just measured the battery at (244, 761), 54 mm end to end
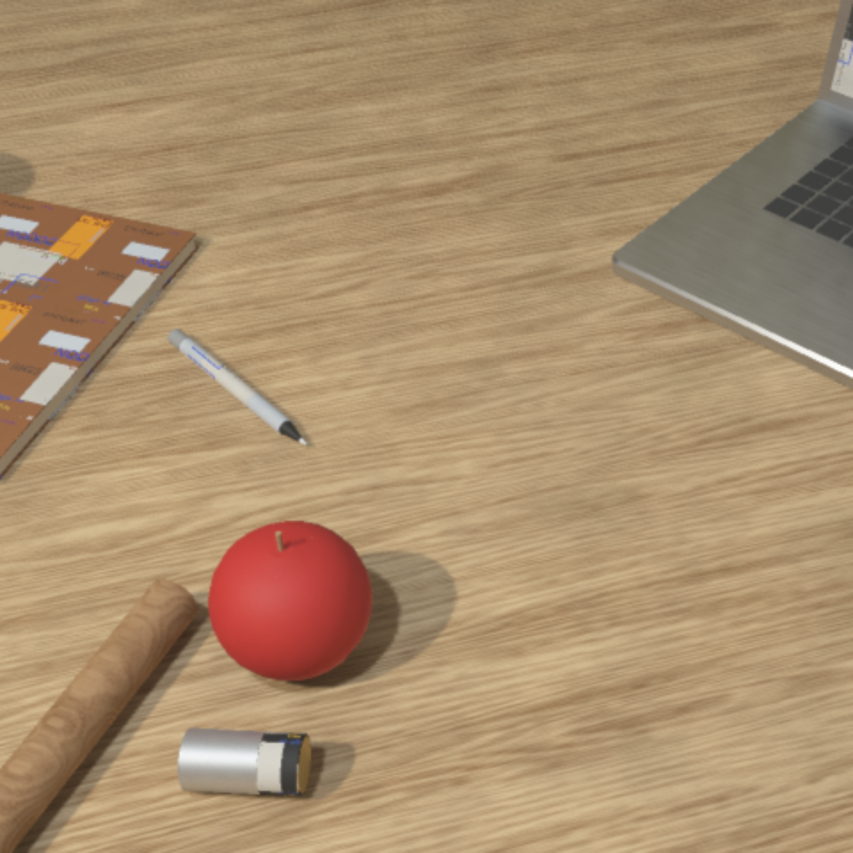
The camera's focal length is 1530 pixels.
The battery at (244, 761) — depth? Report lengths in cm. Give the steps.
Physical span ≈ 5.4 cm (your figure)
Endpoints: (178, 758), (309, 765)
Apparent span = √((309 - 178)² + (765 - 758)²) = 131 px
Distance from the camera = focal length · physical span / apparent span = 1530 · 5.4 / 131 = 63.1 cm
